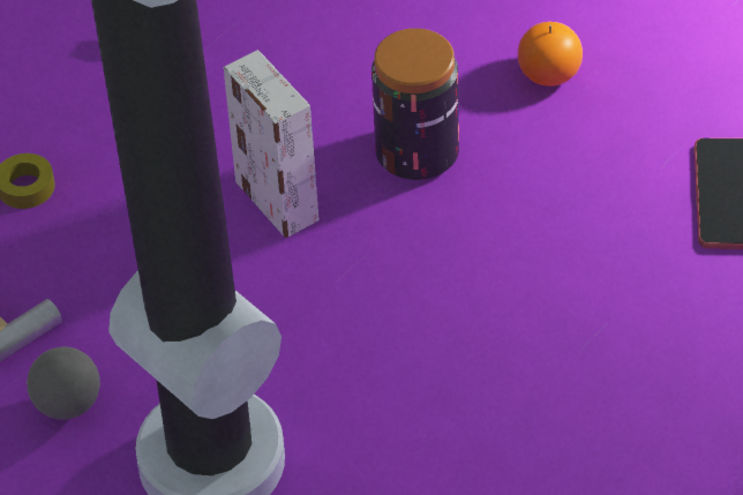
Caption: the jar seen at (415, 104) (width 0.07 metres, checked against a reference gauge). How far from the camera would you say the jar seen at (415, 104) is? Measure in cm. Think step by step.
Real size = 7.0 cm (your figure)
Edges: (372, 105), (457, 102)
Apparent size = sqrt((457 - 372)**2 + (105 - 102)**2) = 85 px
Focal length ~ 2770 px
Distance = focal length * real size / apparent size = 2770 * 7.0 / 85 = 228.1 cm
